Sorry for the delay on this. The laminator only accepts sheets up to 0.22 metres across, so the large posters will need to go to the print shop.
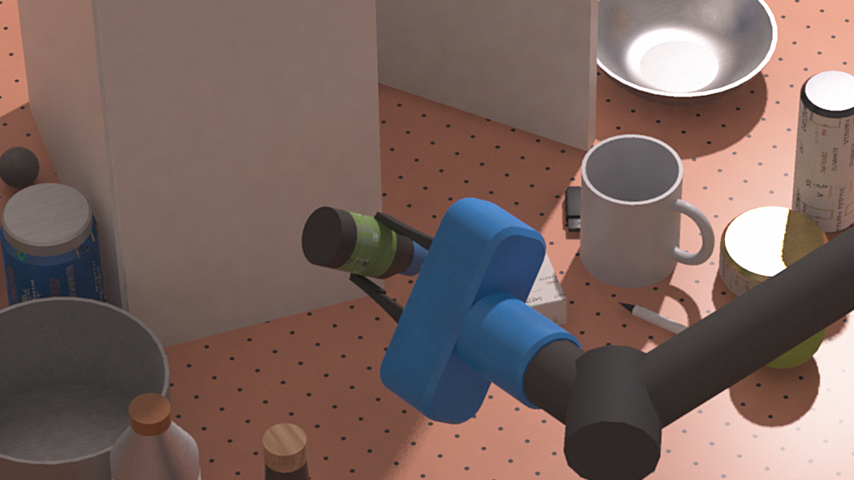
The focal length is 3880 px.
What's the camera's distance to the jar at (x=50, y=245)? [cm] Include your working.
Physical span: about 7.3 cm
Edge pixels: (2, 250), (98, 240)
Apparent span = sqrt((98 - 2)^2 + (250 - 240)^2) = 97 px
Depth = focal length * physical span / apparent span = 3880 * 7.3 / 97 = 292.0 cm
